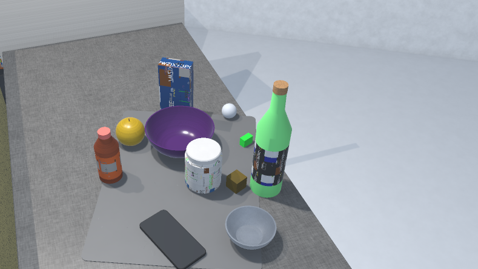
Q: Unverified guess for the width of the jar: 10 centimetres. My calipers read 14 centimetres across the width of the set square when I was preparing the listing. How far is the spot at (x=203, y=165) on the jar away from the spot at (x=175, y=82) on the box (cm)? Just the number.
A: 28
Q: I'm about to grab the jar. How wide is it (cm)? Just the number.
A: 8
